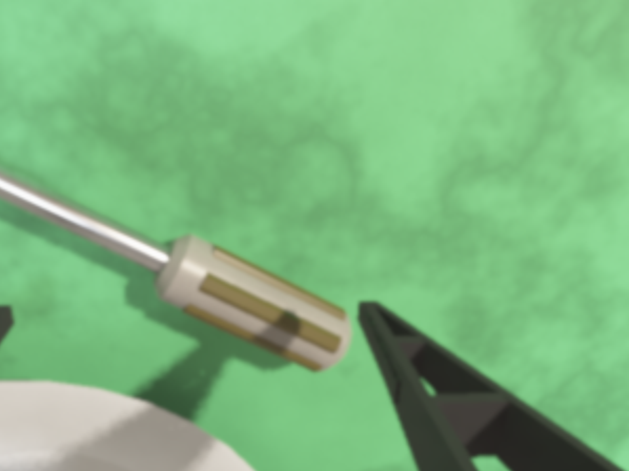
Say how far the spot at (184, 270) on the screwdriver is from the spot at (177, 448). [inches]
2.7
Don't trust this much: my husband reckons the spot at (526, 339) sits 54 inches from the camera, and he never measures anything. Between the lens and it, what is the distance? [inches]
7.5
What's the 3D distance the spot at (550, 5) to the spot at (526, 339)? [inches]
4.1
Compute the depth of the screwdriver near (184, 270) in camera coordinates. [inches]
5.3
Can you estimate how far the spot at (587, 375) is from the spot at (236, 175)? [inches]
5.6
